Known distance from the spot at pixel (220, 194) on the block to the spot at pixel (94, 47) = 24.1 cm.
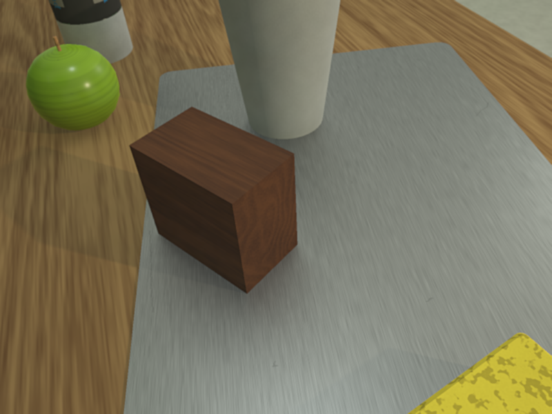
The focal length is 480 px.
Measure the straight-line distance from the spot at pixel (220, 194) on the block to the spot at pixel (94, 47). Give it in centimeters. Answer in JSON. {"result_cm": 24.1}
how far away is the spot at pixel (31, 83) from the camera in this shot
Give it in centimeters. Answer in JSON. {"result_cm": 27.3}
